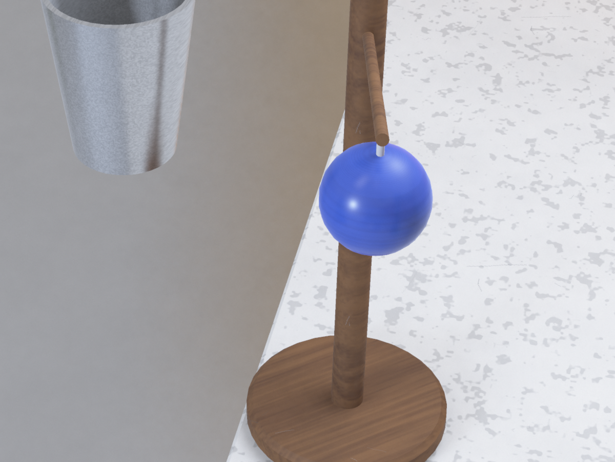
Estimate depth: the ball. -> Depth: 671 mm.
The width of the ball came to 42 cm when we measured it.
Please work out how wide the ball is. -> That 42 cm doesn't fit this picture. I'd estimate 42 mm.
